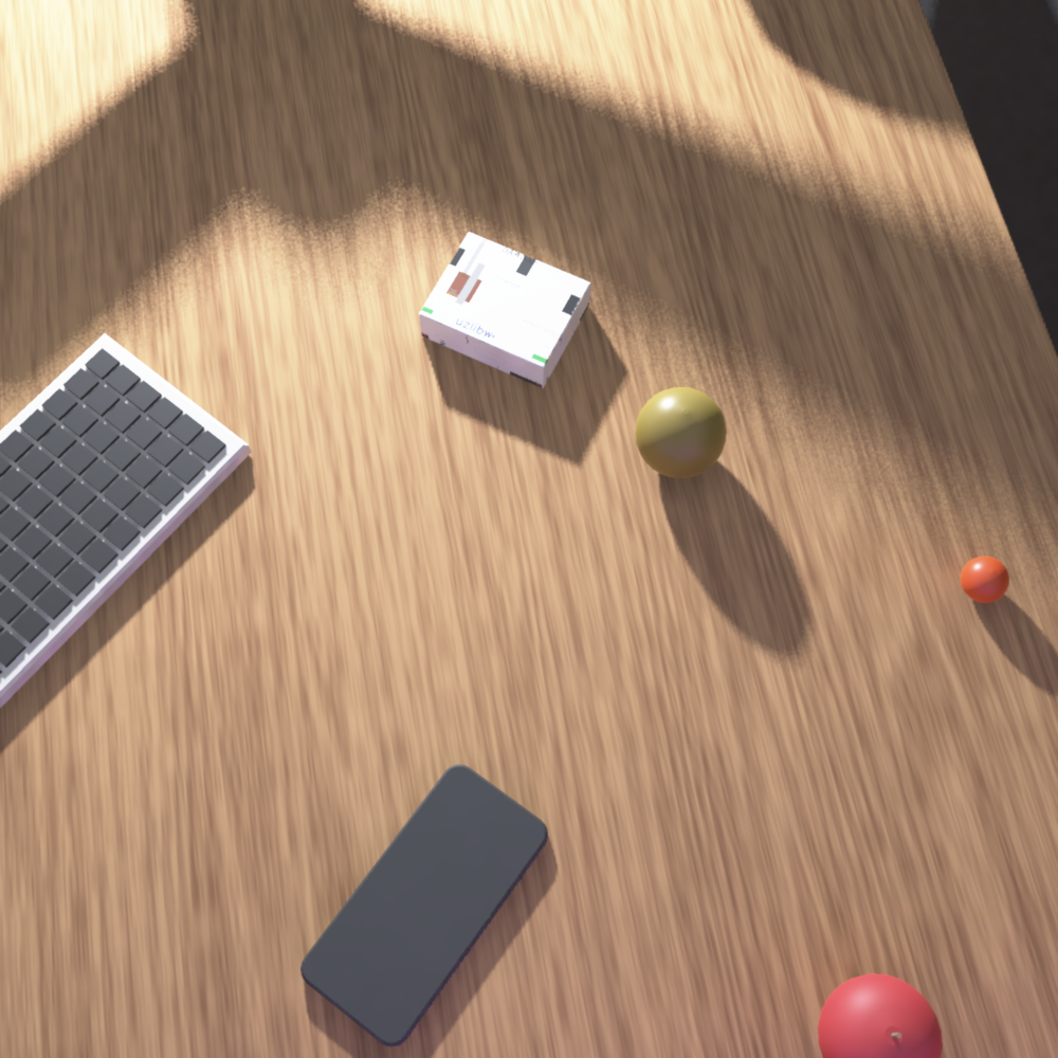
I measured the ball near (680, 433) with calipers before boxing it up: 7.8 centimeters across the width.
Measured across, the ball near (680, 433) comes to 7.8 centimeters.
